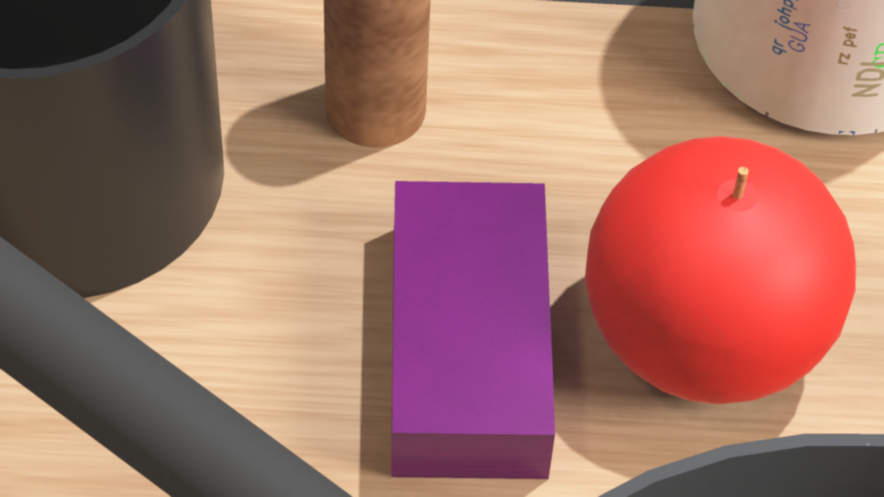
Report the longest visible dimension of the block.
85 mm

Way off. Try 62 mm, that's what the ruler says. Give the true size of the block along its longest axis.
62 mm

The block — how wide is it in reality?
31 mm

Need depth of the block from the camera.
419 mm

